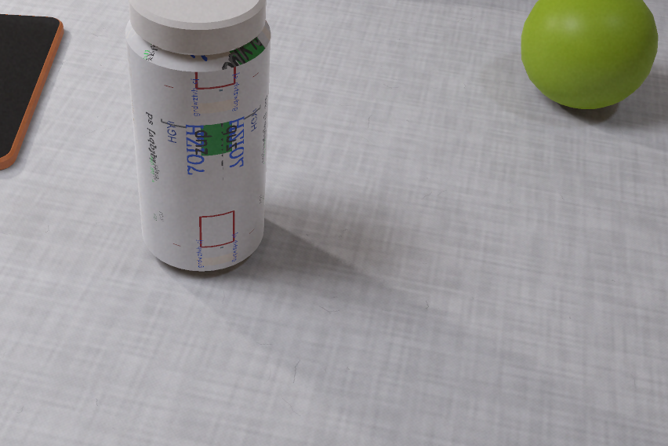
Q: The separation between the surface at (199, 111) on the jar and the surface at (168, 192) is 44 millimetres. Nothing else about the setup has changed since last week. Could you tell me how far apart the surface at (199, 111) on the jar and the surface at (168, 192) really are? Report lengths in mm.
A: 44
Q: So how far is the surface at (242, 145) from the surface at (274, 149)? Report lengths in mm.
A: 110
